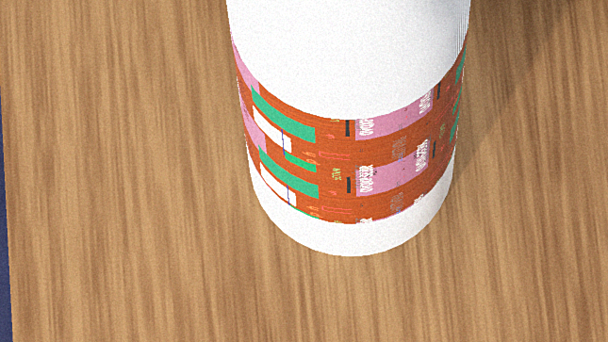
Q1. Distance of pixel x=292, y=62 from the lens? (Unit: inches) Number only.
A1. 29.3

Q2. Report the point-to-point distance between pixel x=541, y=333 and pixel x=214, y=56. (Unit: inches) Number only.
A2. 6.4

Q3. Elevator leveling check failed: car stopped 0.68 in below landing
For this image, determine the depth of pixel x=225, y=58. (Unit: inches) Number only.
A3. 37.3

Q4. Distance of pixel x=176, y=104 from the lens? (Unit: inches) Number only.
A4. 37.1

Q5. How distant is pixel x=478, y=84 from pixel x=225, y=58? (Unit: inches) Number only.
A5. 3.8

